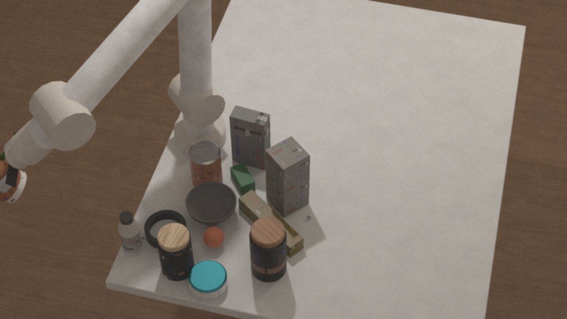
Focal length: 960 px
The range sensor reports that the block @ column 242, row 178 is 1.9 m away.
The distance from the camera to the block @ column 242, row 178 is 1.9 m.
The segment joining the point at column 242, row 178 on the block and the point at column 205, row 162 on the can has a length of 0.1 m.
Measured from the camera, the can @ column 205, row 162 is 1.8 m away.
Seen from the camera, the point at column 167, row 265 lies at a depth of 1.7 m.
